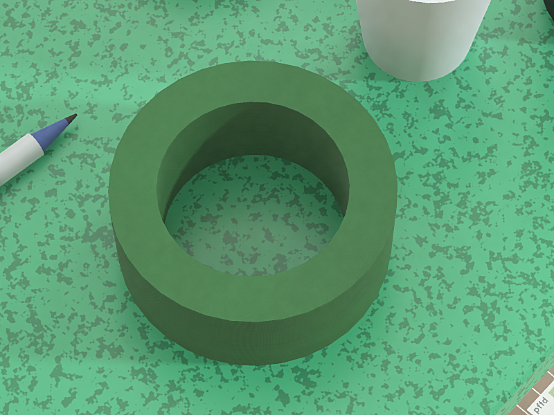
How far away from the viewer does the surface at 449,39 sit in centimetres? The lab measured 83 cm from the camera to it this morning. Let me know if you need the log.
83
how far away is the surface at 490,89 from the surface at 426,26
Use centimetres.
7
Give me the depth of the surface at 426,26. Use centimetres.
81
